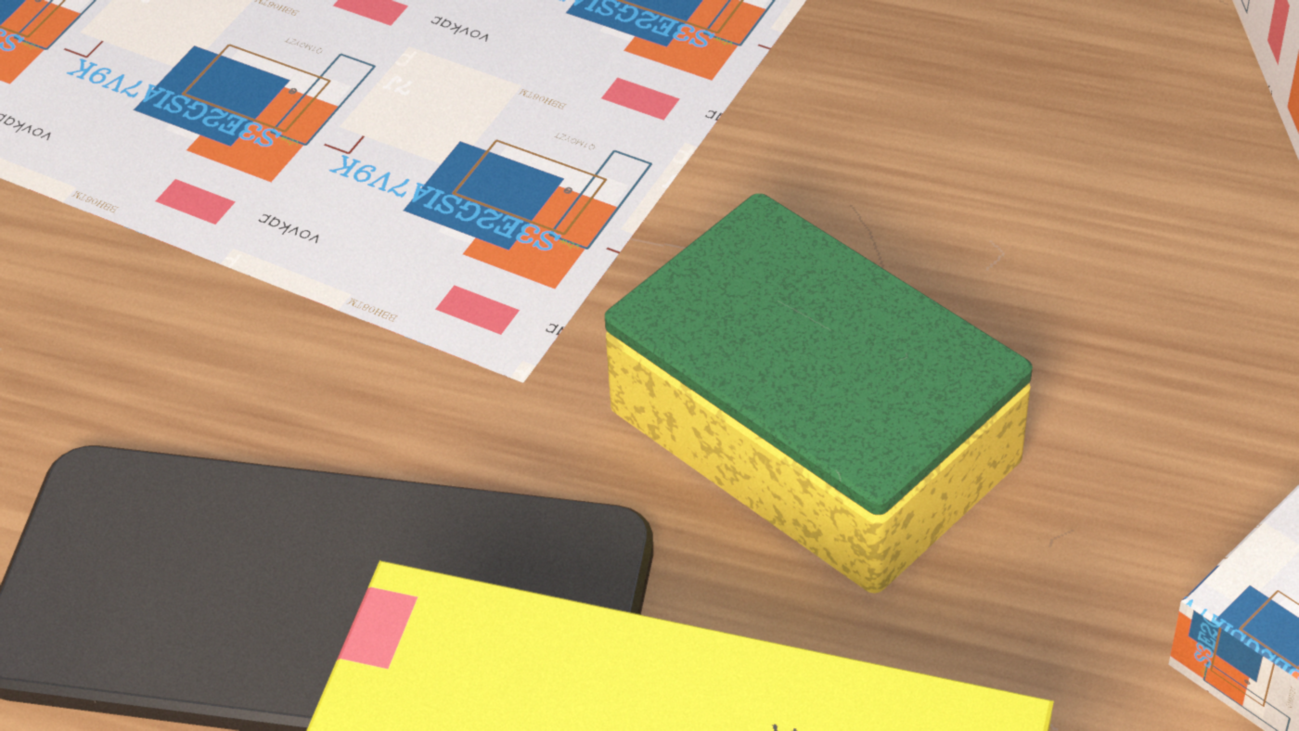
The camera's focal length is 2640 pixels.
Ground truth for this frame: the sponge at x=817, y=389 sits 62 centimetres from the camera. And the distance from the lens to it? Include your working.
Depth ≈ 62.0 cm (given)
Answer: 62.0 cm
